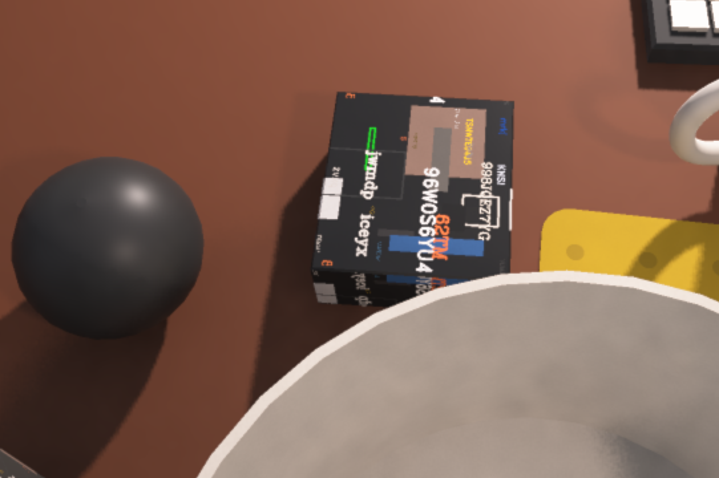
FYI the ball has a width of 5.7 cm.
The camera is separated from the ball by 27.2 cm.
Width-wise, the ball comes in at 5.7 cm.
